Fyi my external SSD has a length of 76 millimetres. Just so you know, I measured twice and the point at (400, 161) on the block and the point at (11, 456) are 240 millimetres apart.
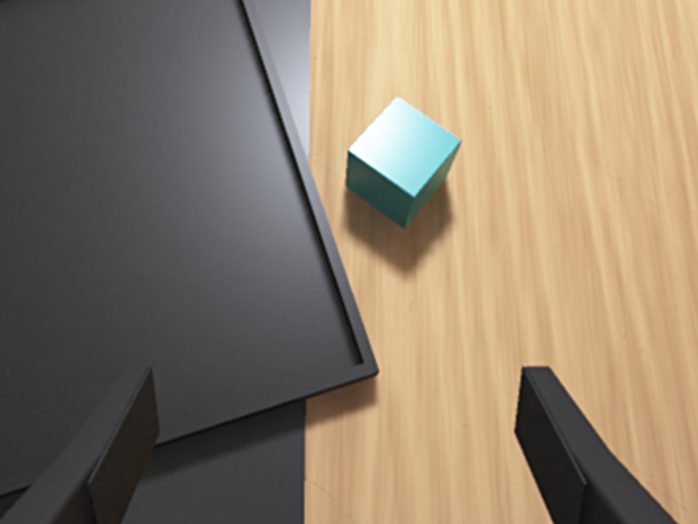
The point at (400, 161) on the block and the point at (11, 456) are 240 millimetres apart.
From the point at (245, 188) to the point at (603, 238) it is 206 millimetres.
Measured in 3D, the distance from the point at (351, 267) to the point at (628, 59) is 228 millimetres.
